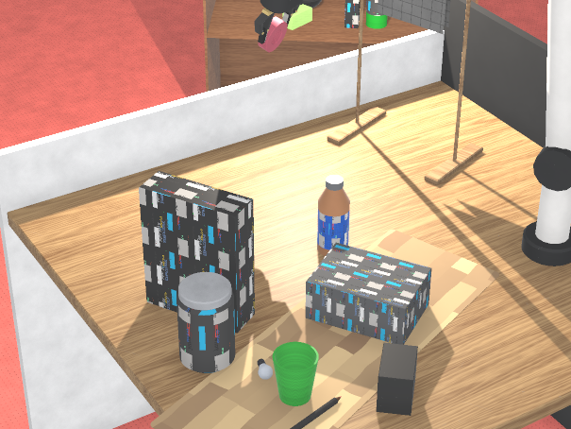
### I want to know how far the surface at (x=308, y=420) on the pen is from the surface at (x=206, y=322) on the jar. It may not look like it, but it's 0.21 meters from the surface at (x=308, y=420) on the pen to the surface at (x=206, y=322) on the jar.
0.21 meters.

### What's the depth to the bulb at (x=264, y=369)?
Approximately 1.96 meters.

